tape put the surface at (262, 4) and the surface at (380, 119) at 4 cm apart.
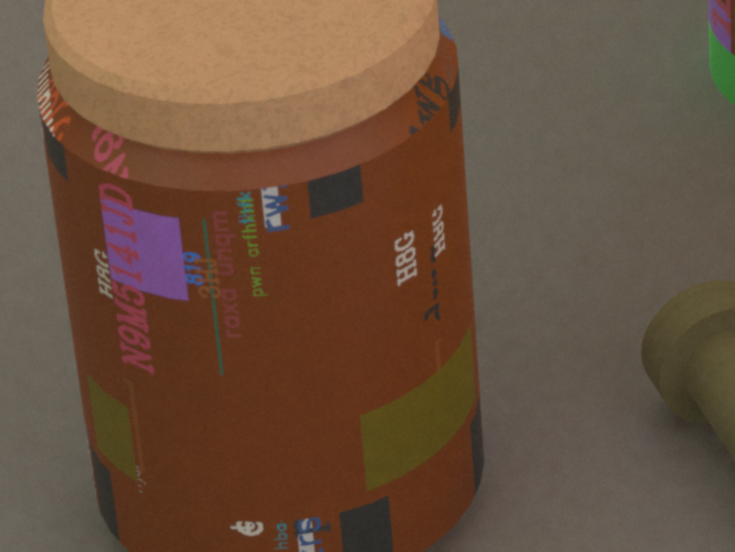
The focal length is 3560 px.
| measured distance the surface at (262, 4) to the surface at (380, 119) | 4 cm. |
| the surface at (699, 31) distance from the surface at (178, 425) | 30 cm. |
